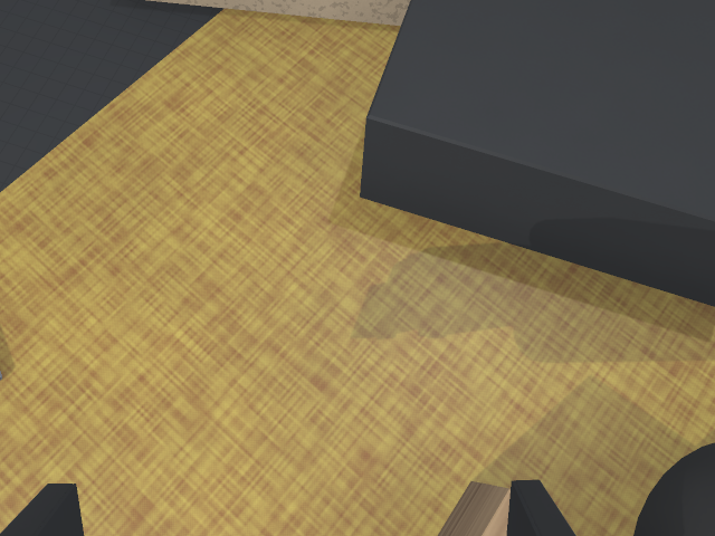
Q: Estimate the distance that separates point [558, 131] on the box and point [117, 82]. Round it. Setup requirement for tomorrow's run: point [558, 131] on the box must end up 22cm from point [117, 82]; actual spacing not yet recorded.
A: Just about 17cm.
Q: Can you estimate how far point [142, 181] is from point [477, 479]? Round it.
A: Just about 16cm.
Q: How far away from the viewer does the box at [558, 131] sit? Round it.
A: The box at [558, 131] sits about 16cm away.
